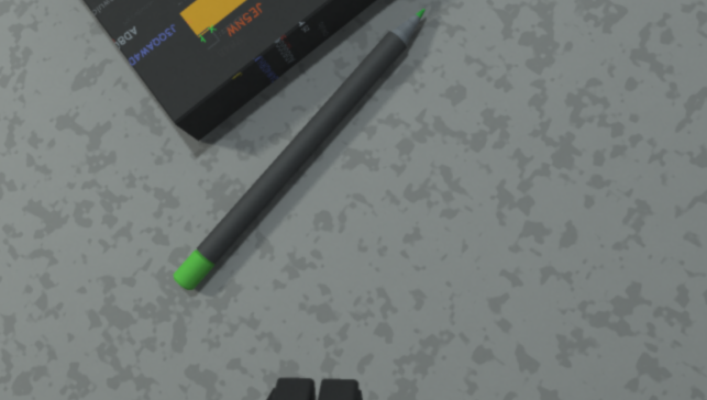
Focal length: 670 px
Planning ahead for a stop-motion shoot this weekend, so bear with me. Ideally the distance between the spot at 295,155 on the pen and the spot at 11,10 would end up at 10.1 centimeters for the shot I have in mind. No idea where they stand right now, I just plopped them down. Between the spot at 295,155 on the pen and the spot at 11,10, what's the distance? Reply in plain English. Measured point to point, the spot at 295,155 on the pen and the spot at 11,10 are 14.3 centimeters apart.
